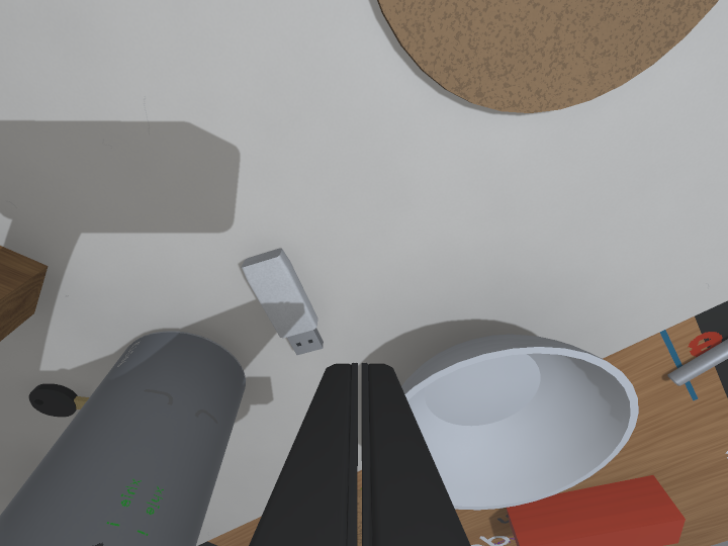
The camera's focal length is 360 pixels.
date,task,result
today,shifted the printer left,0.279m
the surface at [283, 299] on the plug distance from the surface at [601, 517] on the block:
0.235m.
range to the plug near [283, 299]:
0.137m.
